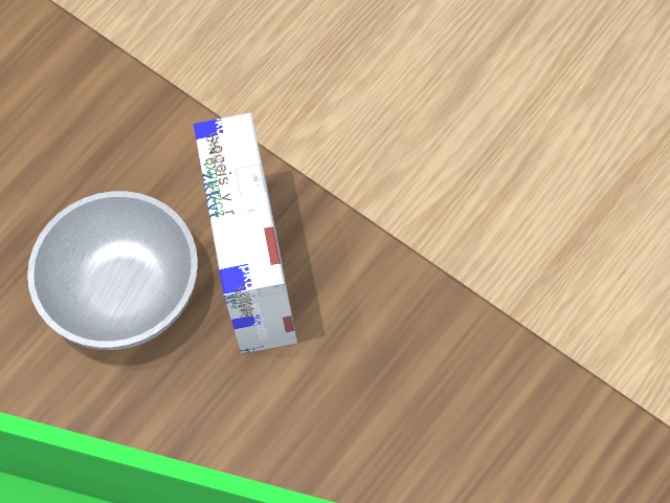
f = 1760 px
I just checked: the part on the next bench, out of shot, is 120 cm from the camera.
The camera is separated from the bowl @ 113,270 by 85 cm.
